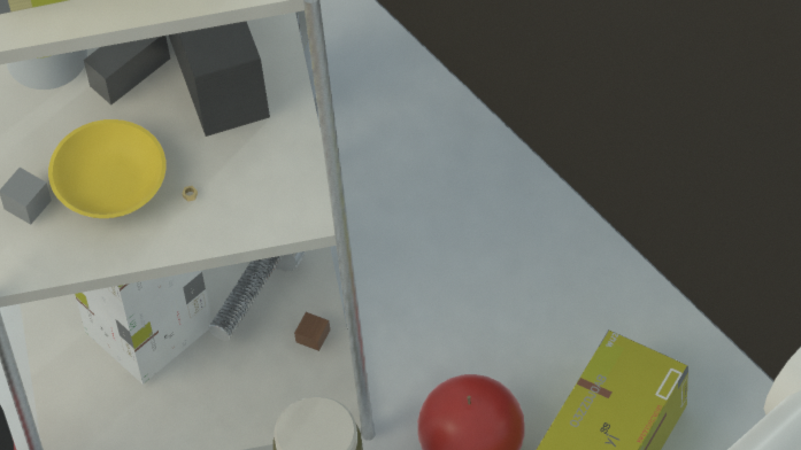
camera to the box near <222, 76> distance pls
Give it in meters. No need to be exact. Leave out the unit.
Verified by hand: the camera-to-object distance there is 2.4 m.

2.4

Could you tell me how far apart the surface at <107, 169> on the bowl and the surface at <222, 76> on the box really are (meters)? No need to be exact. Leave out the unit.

0.1

